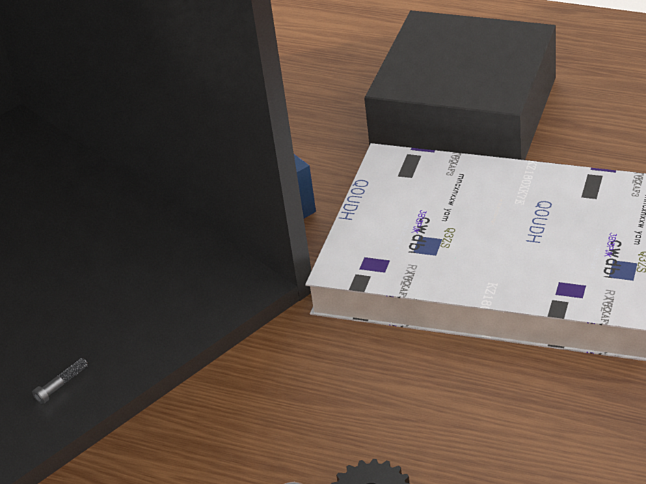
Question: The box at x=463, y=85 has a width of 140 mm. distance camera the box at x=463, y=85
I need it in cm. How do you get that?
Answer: Real span ≈ 14.0 cm (as stated)
Edge pixels: (375, 76), (549, 92)
Apparent span = sqrt((549 - 375)^2 + (92 - 76)^2) = 175 px
Focal length ≈ 1470 px
Distance from the camera = focal length * real span / apparent span = 1470 * 14.0 / 175 = 117.6 cm
